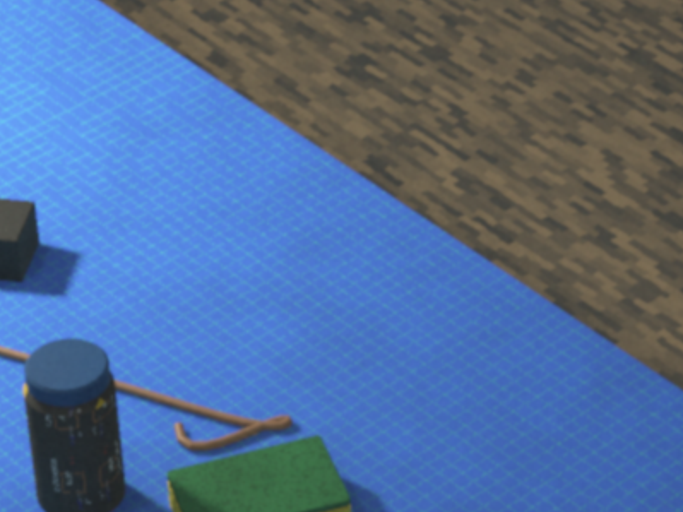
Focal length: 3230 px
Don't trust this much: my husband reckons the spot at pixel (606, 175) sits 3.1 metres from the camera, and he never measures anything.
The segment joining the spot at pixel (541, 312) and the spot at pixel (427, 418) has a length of 0.14 metres.
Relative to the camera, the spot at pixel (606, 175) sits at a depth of 3.55 metres.
